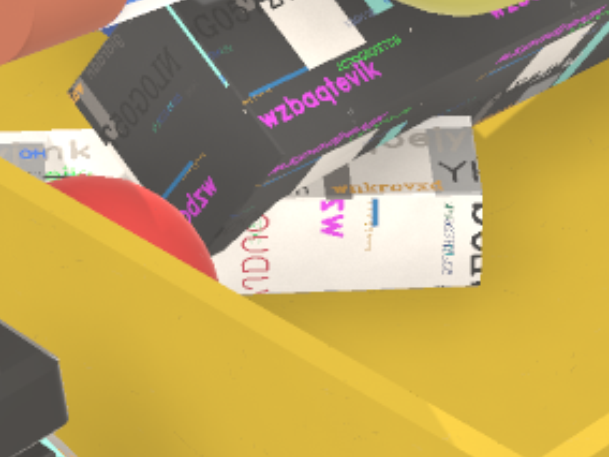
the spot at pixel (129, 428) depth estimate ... 1.6 m
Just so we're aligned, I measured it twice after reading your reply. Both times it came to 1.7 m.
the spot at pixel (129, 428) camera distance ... 1.7 m
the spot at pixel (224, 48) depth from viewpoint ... 1.9 m
